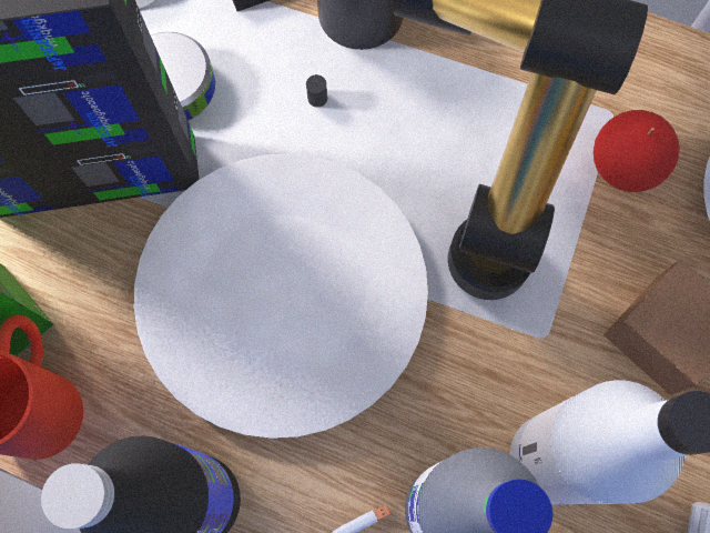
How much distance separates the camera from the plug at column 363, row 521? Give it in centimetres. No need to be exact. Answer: 65
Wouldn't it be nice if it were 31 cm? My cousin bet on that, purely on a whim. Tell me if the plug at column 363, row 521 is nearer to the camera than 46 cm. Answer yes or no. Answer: no
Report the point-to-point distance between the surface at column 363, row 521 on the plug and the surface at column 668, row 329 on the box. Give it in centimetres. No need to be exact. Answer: 30
